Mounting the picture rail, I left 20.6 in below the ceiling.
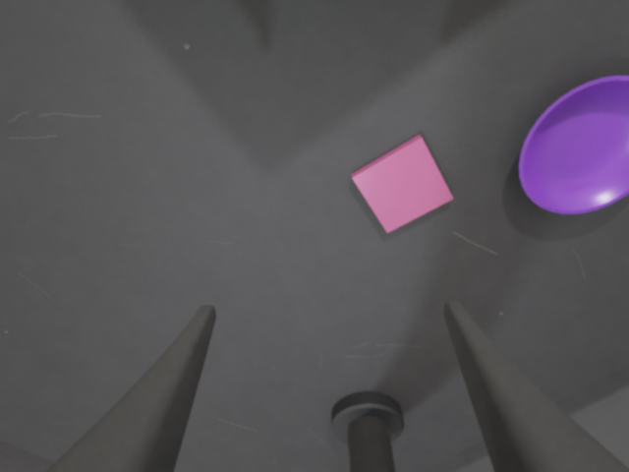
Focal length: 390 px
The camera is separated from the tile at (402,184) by 12.8 in.
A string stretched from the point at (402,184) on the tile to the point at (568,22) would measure 6.2 in.
